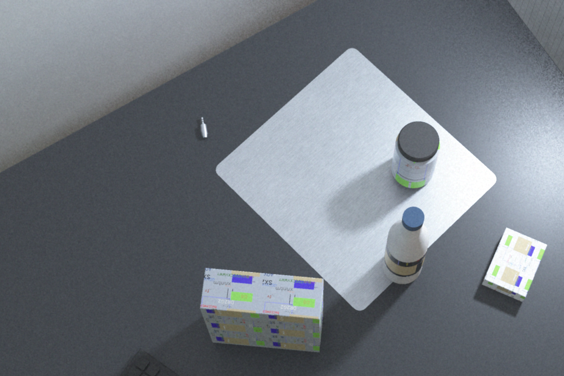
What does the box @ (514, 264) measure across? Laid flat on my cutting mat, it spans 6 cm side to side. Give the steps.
Physical size = 6.0 cm (given)
Answer: 6.0 cm
